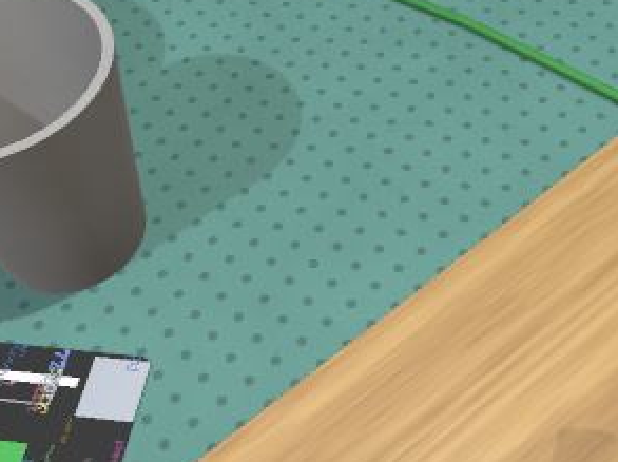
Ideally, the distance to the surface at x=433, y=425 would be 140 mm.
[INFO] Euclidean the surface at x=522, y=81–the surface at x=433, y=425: 134 mm
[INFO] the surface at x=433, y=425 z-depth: 241 mm
